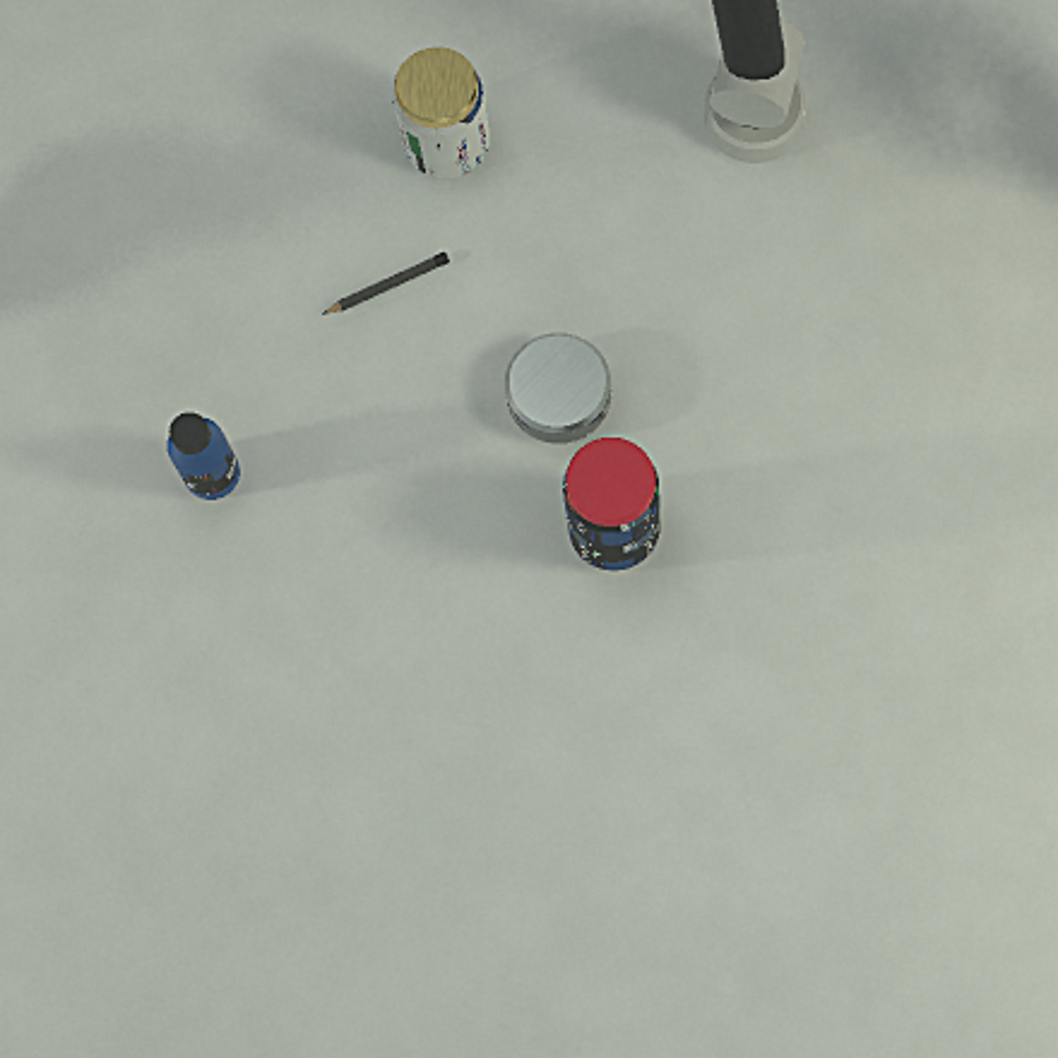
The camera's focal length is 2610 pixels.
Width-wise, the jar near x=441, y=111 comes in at 7 centimeters.
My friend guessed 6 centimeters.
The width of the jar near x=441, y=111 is 7 centimeters.
